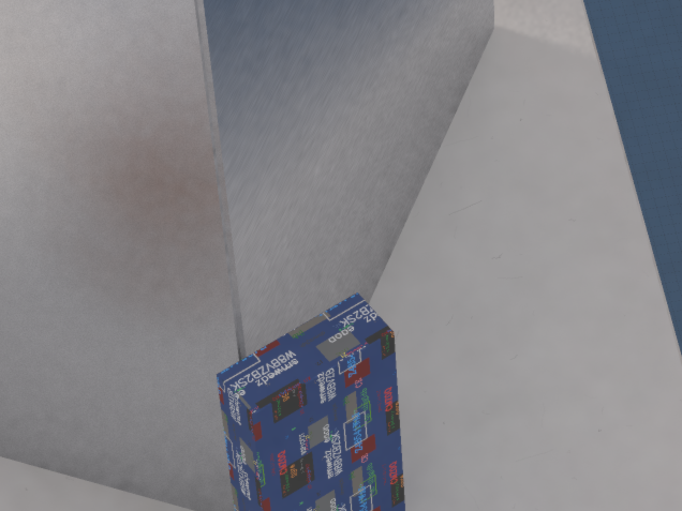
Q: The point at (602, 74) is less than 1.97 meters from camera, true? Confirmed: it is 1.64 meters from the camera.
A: Yes.
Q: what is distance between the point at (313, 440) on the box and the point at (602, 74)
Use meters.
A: 0.33
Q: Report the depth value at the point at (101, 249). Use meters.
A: 1.36
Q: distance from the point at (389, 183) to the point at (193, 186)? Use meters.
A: 0.25
